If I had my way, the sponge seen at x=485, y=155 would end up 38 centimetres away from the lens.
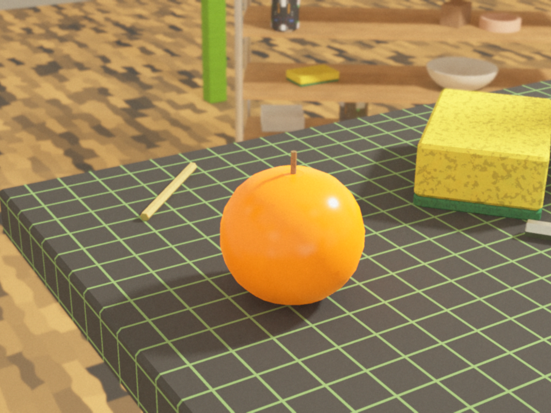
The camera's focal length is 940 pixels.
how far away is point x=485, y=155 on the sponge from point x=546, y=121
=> around 6.7 centimetres
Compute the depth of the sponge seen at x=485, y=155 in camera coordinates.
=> around 50.1 centimetres
